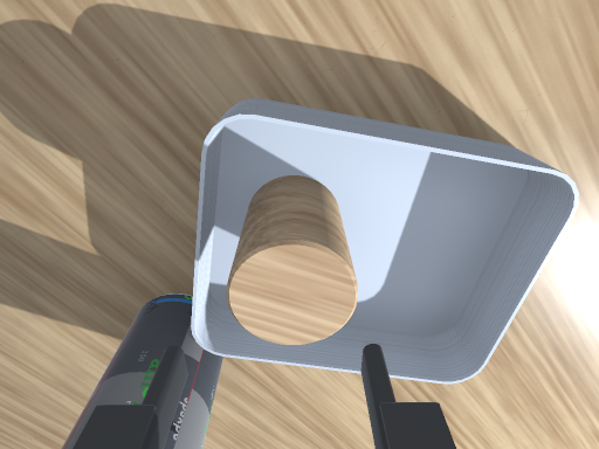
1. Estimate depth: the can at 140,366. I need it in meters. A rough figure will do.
0.2 m
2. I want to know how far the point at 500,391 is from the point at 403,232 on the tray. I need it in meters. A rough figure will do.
0.18 m
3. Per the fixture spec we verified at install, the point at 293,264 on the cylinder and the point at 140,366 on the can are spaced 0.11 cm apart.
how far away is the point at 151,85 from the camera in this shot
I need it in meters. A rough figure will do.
0.19 m
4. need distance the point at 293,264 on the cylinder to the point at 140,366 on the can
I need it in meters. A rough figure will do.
Roughly 0.11 m. The 0.11 cm figure must have the wrong number or unit.
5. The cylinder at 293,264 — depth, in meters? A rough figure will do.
0.15 m
